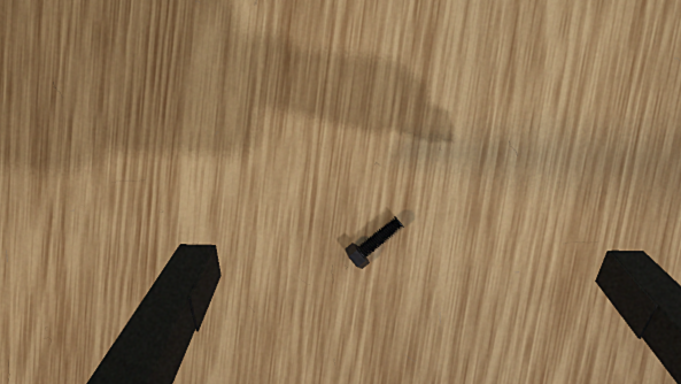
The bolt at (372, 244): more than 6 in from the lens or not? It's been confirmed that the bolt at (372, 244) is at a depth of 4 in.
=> no
